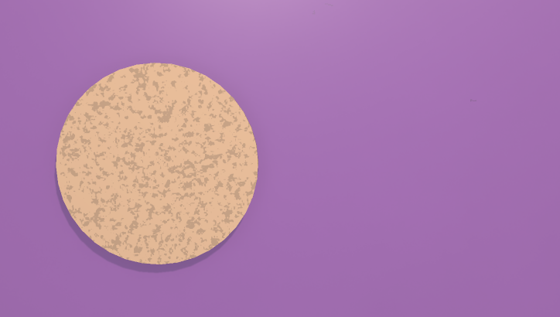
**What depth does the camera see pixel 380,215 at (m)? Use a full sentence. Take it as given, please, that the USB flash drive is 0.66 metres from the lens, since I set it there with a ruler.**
The z-distance from the camera to pixel 380,215 is 0.224 metres.

